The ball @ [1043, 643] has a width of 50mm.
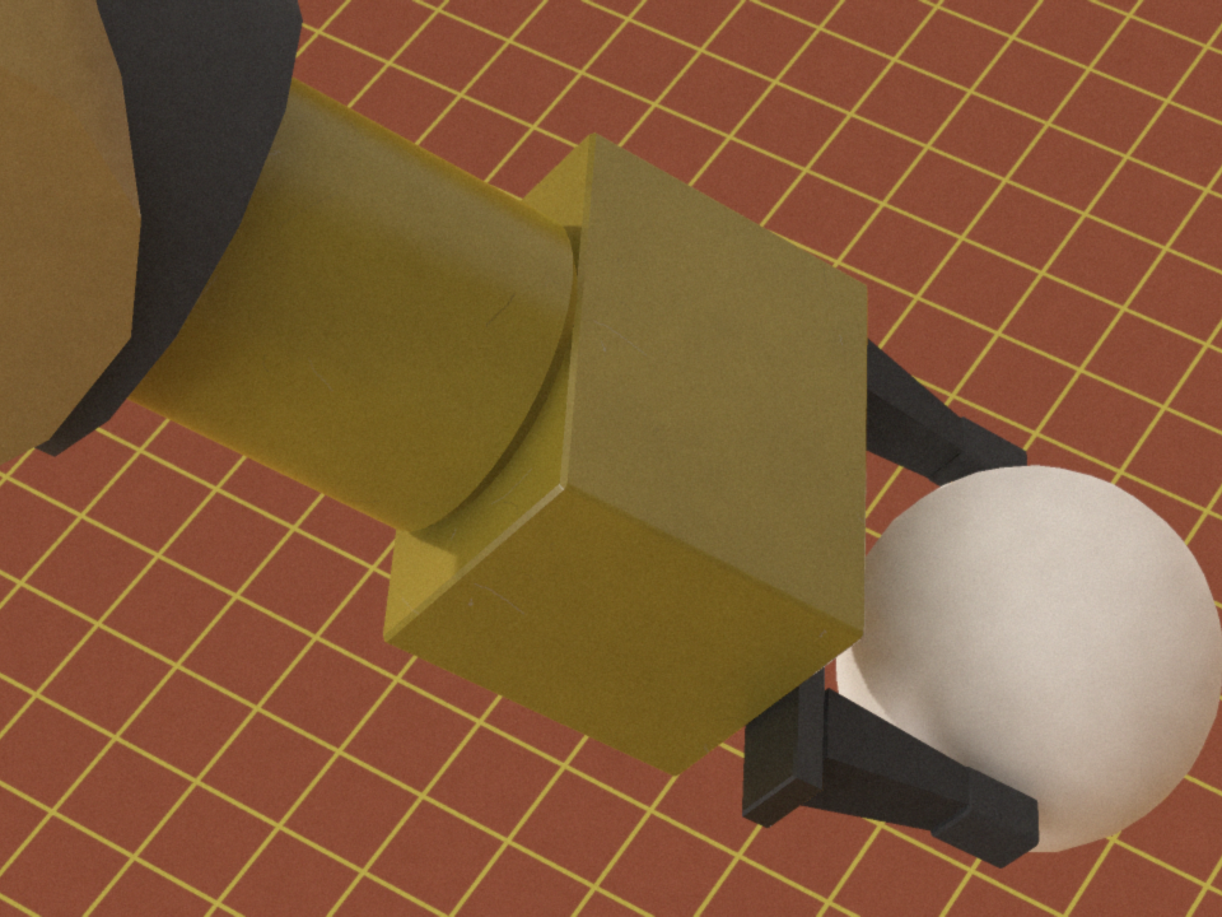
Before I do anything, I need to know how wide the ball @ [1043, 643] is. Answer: 50mm
